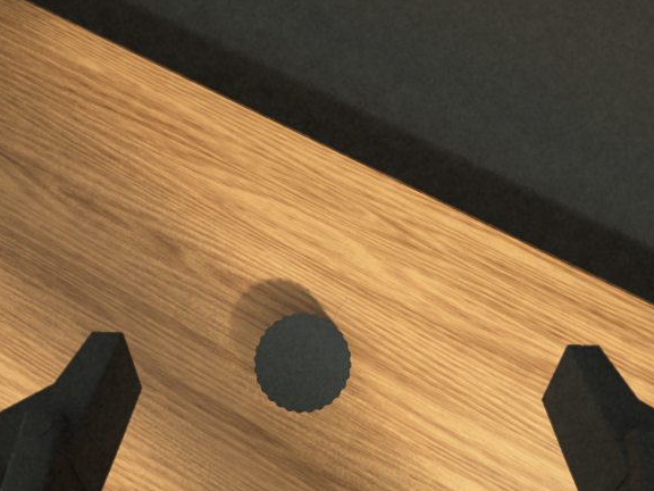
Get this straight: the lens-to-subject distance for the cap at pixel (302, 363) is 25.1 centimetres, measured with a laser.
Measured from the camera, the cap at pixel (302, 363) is 25.1 centimetres away.
